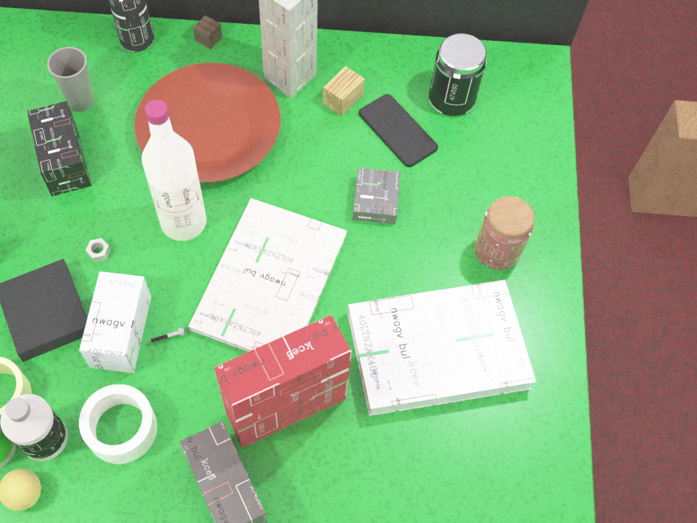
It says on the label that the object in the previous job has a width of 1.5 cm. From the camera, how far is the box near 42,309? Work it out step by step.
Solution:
Real size ≈ 11.3 cm
Edges: (7, 323), (79, 296)
Apparent size = √((79 − 7)² + (323 − 296)²) = 77 px
Focal length ≈ 890 px
Distance from the camera = focal length × real size ÷ apparent size = 890 × 11.3 ÷ 77 = 130.6 cm
